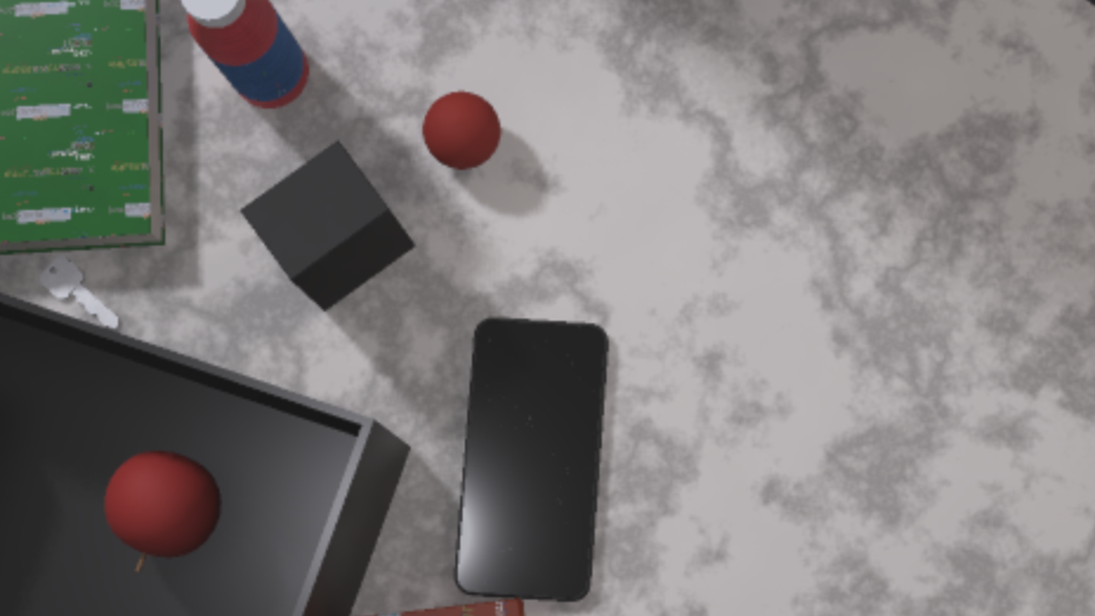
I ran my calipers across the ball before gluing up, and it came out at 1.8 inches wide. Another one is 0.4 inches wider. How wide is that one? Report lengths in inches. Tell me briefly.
That would be 2.2 inches.
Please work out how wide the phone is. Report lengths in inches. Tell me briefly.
Edge to edge, the phone spans 3.2 inches.
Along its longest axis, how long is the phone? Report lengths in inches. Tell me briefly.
Along its longest axis, the phone measures 6.7 inches.
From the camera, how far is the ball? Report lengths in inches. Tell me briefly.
The camera sees the ball at a depth of 50.1 inches.
